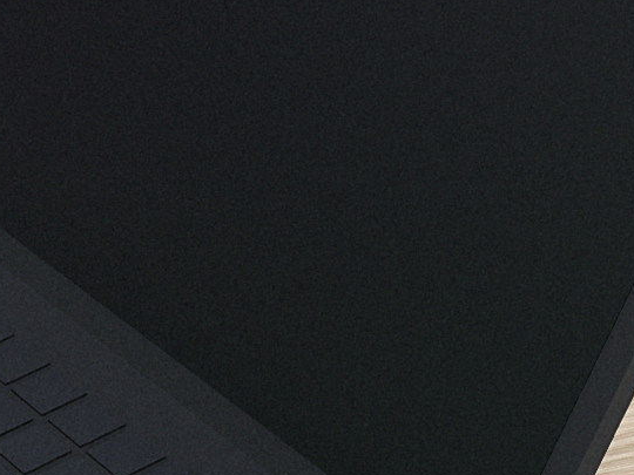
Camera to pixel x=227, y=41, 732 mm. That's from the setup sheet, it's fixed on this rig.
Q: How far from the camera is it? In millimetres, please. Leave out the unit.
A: 732
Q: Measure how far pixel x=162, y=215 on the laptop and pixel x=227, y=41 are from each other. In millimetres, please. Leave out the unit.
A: 55
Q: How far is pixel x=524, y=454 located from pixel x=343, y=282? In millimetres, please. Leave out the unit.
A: 78
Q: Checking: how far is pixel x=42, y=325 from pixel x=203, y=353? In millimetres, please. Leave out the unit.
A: 62
